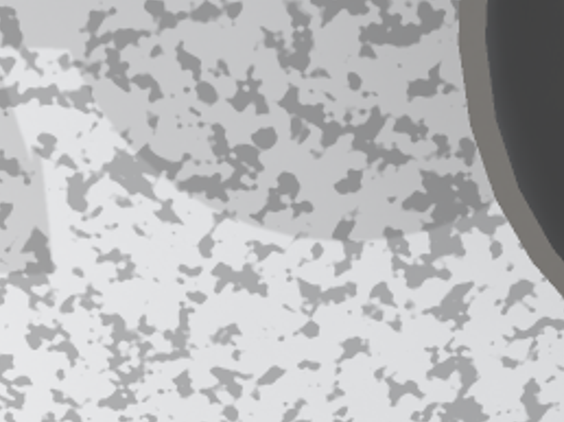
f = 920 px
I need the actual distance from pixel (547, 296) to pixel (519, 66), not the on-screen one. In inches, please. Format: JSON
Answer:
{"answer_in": 2.1}
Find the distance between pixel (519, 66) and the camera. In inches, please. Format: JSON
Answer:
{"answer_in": 4.8}
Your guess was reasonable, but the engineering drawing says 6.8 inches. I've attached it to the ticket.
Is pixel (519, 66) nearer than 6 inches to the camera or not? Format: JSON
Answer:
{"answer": false}
